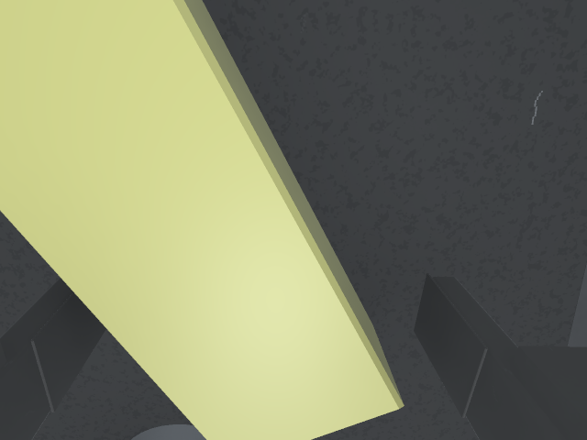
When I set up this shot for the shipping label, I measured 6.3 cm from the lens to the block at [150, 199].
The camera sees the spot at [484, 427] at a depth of 7.2 cm.
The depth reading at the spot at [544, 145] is 9.7 cm.
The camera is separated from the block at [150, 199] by 6.3 cm.
